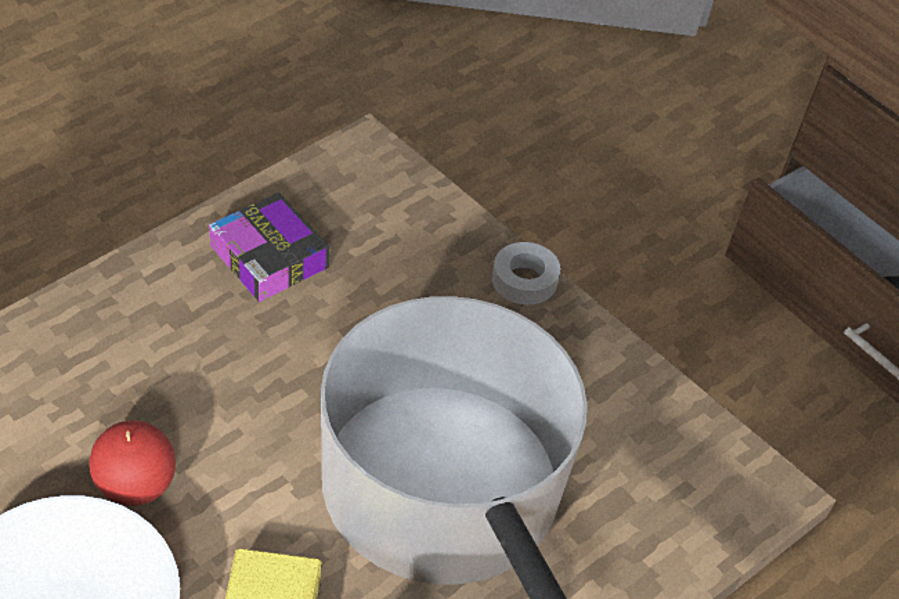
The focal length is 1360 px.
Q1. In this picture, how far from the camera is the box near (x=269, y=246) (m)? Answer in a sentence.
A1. It's about 1.23 m away.

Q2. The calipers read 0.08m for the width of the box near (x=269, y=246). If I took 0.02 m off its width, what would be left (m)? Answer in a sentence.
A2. That comes to 0.06 m.

